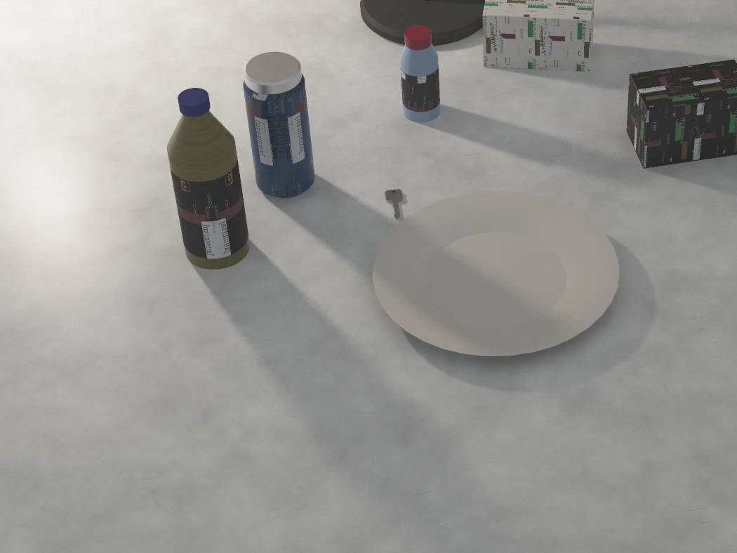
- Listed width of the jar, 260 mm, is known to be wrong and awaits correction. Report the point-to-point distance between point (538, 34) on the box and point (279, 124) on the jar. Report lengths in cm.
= 37
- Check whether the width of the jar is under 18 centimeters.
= yes
